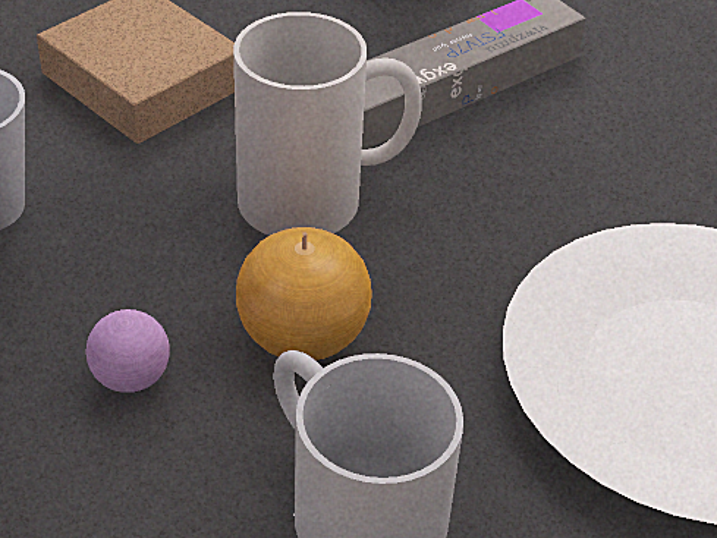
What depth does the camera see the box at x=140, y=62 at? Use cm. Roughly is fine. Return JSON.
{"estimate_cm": 86}
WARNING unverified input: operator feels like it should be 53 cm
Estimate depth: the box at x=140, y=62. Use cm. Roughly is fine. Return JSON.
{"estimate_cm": 86}
